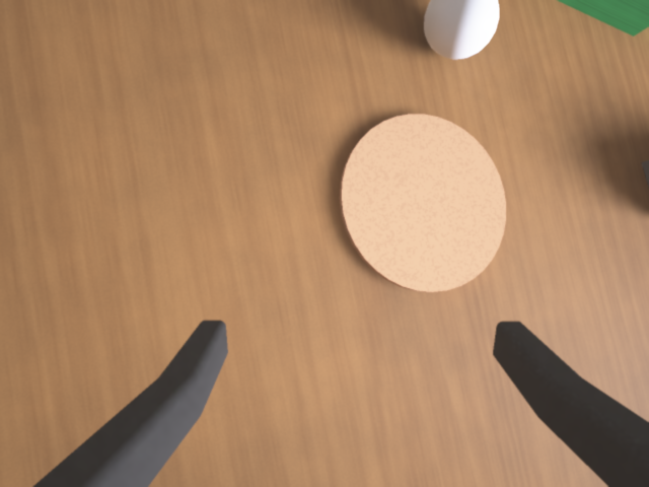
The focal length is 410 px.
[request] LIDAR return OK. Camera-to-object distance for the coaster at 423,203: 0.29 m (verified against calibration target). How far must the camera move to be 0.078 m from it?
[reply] 0.212 m
